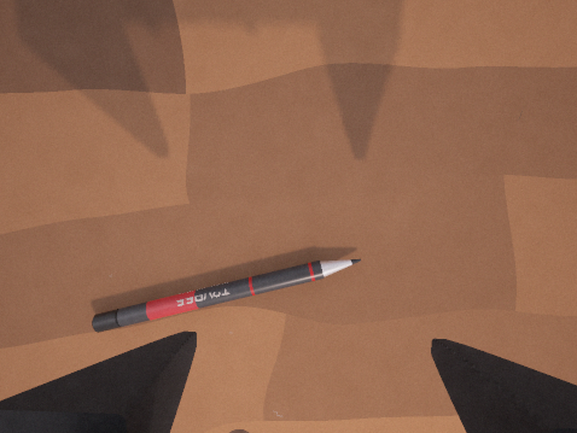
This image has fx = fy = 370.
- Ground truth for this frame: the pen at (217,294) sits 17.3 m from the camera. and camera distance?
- 17.3 m can't be right. It looks like about 17.3 cm.
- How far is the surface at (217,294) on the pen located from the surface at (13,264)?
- 10.2 cm
